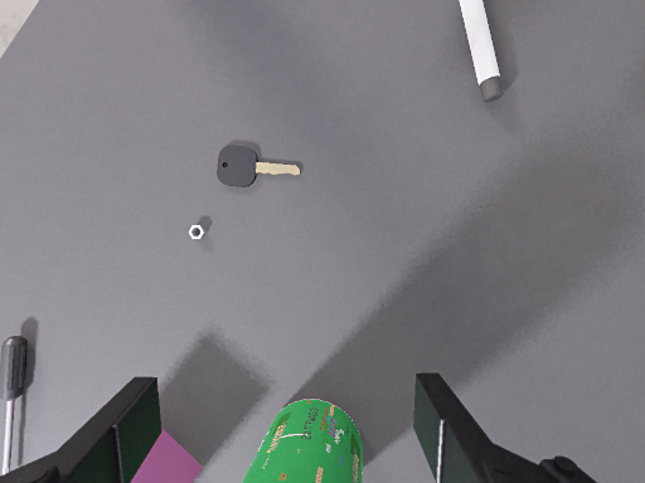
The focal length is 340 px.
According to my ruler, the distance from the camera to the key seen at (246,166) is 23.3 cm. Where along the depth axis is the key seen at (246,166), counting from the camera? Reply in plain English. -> That's given as 23.3 cm.
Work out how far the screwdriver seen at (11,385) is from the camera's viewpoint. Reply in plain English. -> 25 cm.
